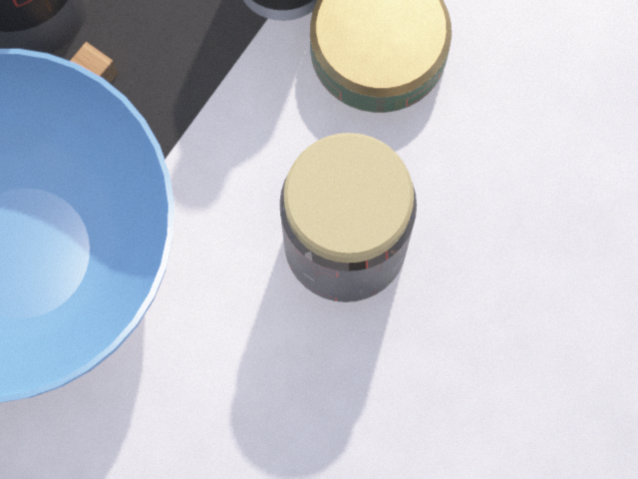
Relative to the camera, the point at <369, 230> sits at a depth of 63.5 centimetres.
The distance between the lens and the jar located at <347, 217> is 63.7 centimetres.
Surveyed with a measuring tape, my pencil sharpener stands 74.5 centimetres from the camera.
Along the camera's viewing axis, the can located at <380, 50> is 73.6 centimetres out.
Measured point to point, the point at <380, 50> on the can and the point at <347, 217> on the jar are 14.2 centimetres apart.
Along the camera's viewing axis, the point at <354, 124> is 76.1 centimetres out.
